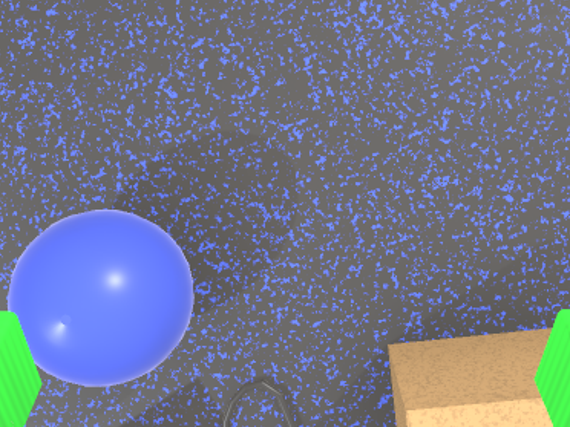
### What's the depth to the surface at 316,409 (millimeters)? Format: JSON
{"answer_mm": 225}

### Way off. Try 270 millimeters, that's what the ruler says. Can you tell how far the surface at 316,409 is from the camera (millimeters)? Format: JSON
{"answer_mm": 270}

